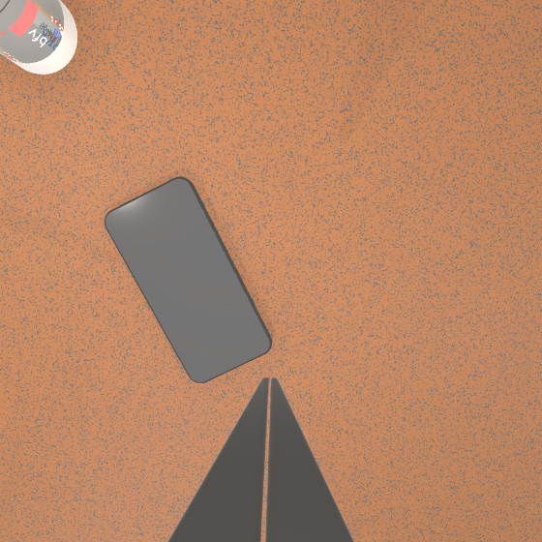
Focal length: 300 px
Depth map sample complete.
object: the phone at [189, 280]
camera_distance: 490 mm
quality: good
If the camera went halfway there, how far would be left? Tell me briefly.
It works out to 245 mm.
